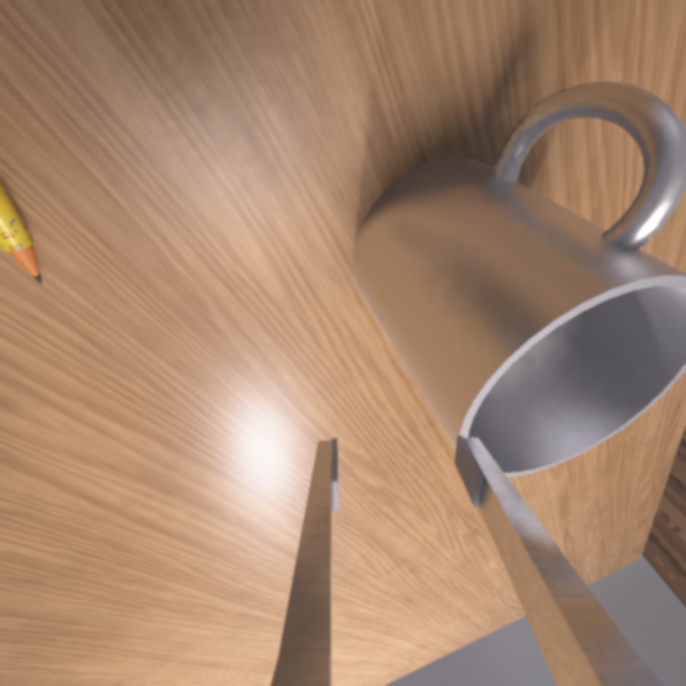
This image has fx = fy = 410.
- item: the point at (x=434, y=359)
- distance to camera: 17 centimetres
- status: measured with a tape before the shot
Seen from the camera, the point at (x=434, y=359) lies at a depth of 17 centimetres.
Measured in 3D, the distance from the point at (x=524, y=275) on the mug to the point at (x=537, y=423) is 11 centimetres.
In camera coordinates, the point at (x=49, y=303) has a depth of 22 centimetres.
